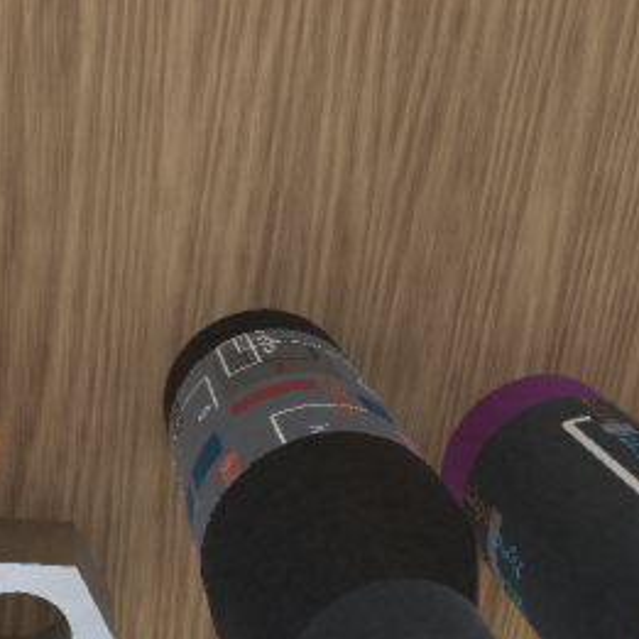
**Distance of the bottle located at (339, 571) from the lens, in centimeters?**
13.6

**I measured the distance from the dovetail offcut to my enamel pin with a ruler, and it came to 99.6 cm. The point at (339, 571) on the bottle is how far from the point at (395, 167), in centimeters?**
11.1

